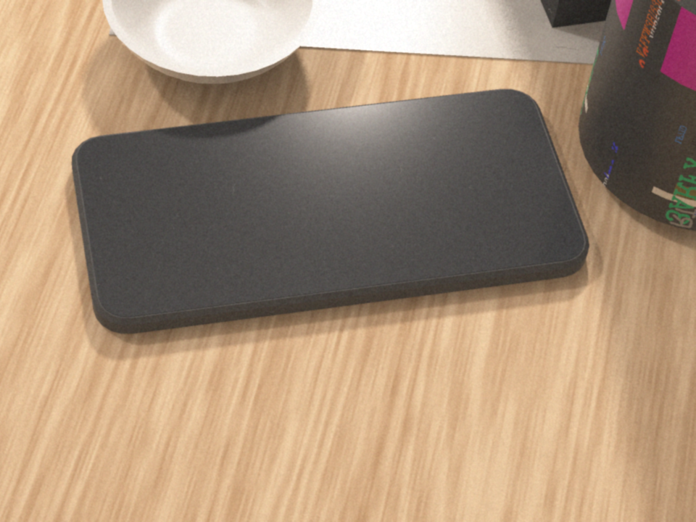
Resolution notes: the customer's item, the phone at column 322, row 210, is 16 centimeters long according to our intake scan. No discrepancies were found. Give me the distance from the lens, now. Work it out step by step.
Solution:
Physical size = 16.0 cm, as given
Edges: (82, 239), (565, 176)
Size in the image = sqrt((565 - 82)**2 + (239 - 176)**2) = 487 px
Focal length ~ 1710 px
Depth = focal length * physical size / size in the image = 1710 * 16.0 / 487 = 56.2 cm
